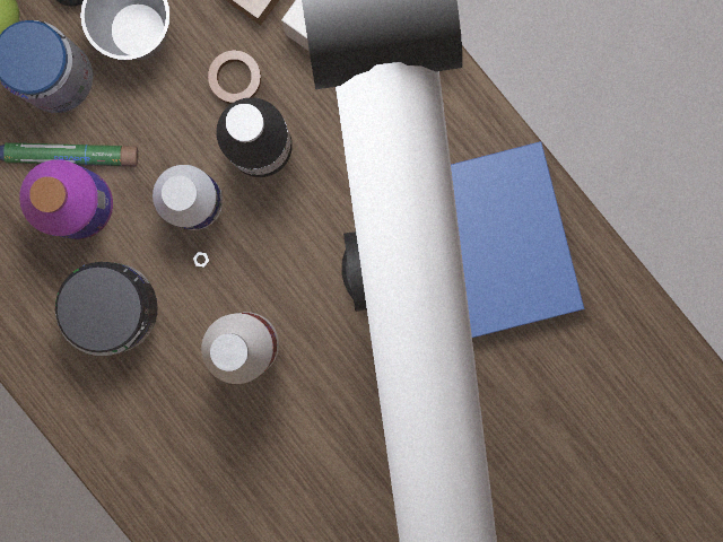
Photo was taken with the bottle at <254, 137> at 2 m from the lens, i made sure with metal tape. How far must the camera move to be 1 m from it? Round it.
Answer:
That would be 1 m.
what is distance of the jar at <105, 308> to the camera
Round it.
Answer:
2.2 m from the camera.
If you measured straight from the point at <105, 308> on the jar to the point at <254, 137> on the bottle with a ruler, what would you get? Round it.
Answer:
0.3 m
